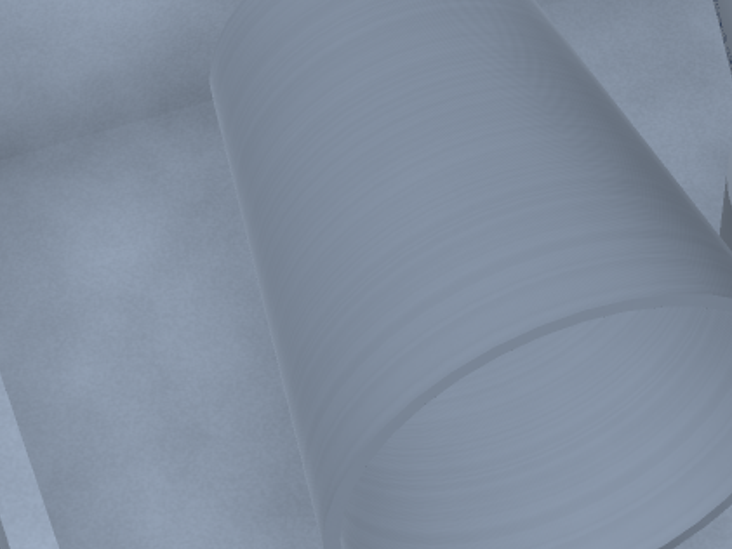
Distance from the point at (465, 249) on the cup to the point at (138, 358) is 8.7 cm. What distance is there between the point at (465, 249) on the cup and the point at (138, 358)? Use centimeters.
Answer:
8.7
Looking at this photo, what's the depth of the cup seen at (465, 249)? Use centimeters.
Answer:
32.4
